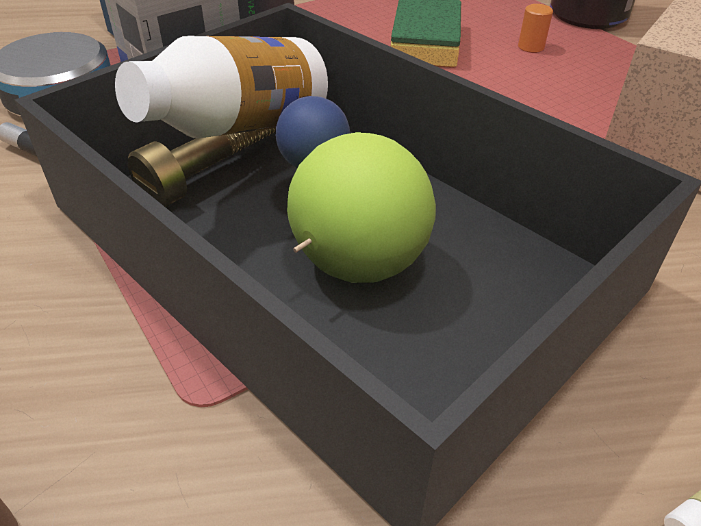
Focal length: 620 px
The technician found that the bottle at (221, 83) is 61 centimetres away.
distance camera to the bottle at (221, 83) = 61 centimetres
